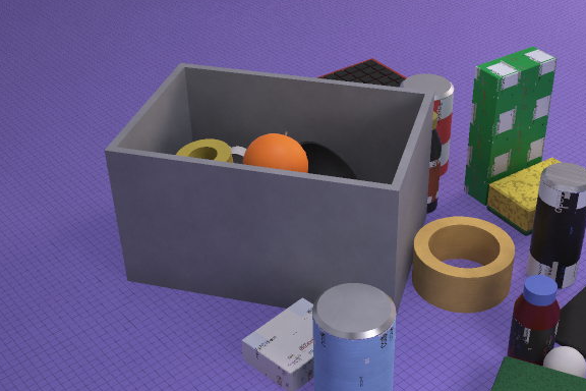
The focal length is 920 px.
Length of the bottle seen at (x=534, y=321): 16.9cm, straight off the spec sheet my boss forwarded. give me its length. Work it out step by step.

Physical size = 16.9 cm, as given
No estimate is needed, so the answer is 16.9 cm.
